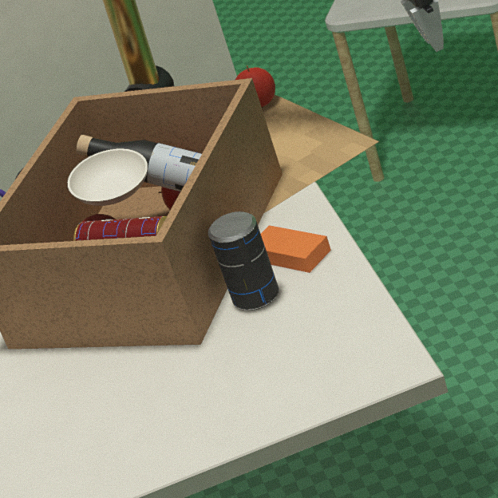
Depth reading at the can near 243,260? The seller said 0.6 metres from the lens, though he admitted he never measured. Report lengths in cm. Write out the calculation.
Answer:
Physical size ~ 6.4 cm
Opposite edges: (220, 268), (266, 253)
Size in the image = sqrt((266 - 220)**2 + (268 - 253)**2) = 48 px
Focal length ~ 1490 px
Depth = focal length * physical size / size in the image = 1490 * 6.4 / 48 = 198.7 cm
